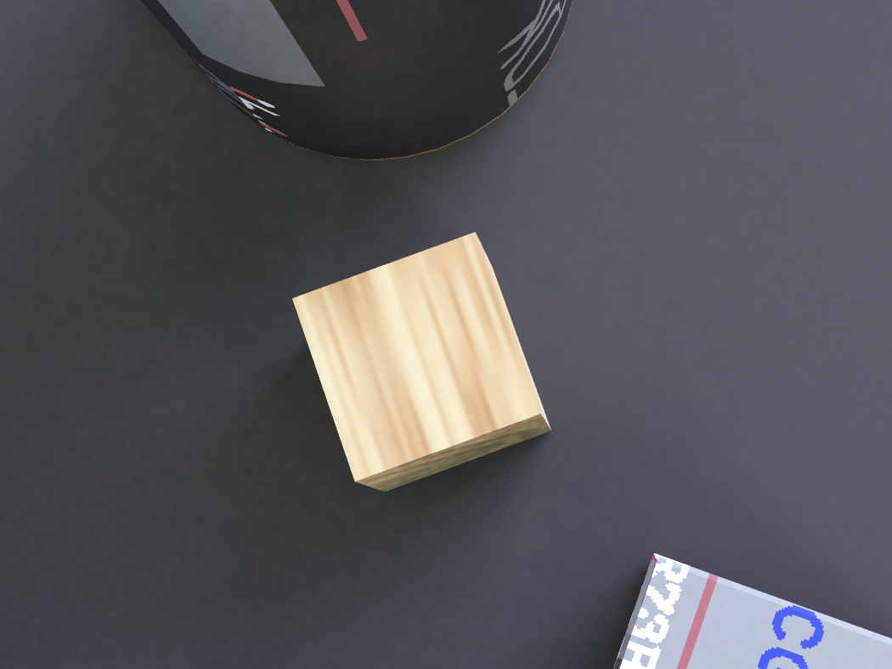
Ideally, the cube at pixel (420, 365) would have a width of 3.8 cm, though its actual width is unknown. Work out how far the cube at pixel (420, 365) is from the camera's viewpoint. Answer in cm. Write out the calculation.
Real size ≈ 2.9 cm
Opposite edges: (327, 398), (515, 330)
Size in pixels = √((515 − 327)² + (398 − 330)²) = 200 px
Focal length ≈ 1700 px
Distance = focal length × real size ÷ size in pixels = 1700 × 2.9 ÷ 200 = 24.6 cm
